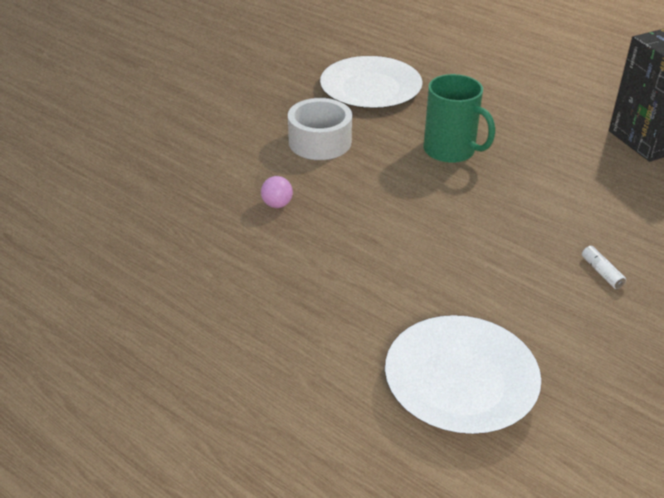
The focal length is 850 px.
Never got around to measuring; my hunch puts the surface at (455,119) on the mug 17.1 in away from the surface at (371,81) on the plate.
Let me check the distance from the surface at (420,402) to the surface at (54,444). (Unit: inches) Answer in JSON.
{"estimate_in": 14.9}
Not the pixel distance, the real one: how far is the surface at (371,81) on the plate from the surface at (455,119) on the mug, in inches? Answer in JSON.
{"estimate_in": 10.3}
